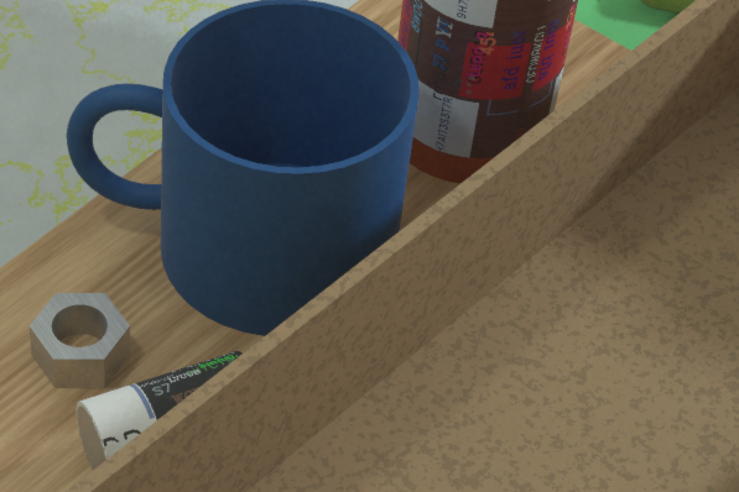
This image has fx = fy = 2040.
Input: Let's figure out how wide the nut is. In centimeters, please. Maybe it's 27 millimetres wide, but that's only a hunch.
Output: About 3.6 centimetres.
